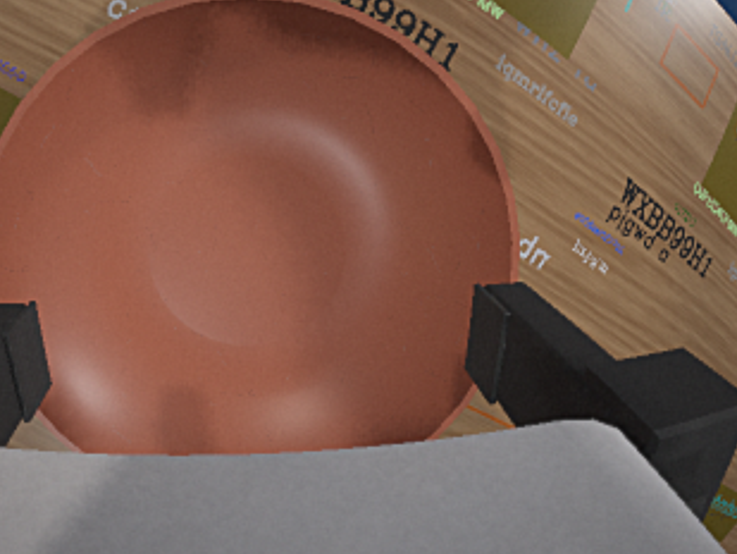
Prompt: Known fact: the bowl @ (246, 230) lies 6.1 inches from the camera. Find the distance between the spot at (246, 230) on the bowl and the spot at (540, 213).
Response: roughly 3.7 inches

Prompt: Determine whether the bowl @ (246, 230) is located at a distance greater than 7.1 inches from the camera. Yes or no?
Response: no

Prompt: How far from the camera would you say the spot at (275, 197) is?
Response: roughly 6 inches

